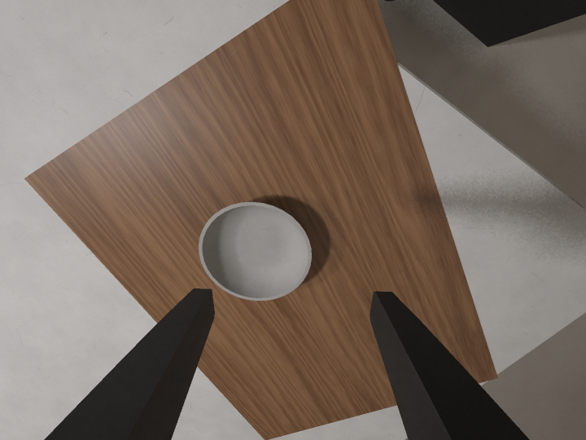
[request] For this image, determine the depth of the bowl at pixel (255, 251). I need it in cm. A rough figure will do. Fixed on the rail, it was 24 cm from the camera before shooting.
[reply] 24 cm
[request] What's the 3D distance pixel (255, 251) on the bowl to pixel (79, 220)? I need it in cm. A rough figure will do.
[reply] 17 cm
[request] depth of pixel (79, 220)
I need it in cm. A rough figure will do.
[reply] 24 cm
